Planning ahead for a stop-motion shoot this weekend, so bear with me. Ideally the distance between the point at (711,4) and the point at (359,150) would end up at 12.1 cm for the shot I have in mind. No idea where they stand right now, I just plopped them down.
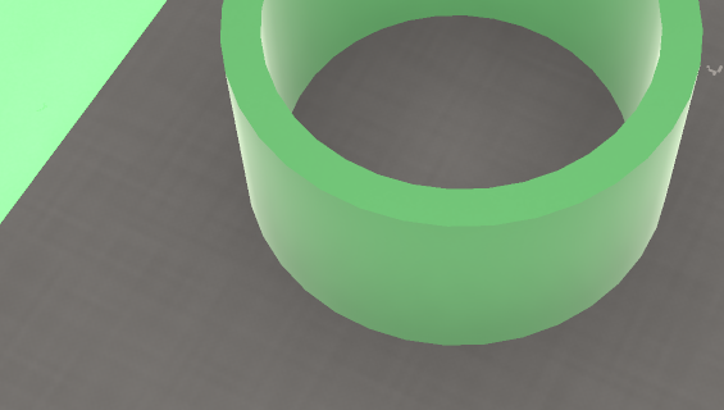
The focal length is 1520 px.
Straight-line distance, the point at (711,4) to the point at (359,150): 9 cm.
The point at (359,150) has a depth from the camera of 33 cm.
